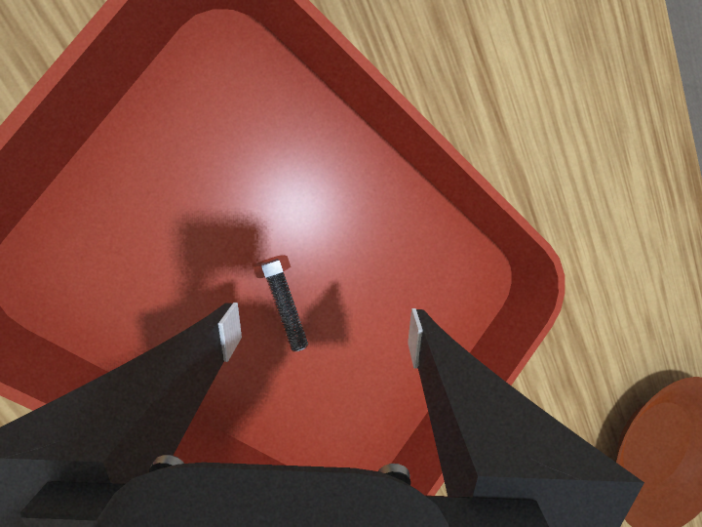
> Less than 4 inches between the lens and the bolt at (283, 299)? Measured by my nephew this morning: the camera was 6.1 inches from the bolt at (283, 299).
No.
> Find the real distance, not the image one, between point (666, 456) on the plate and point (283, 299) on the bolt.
12.8 inches.
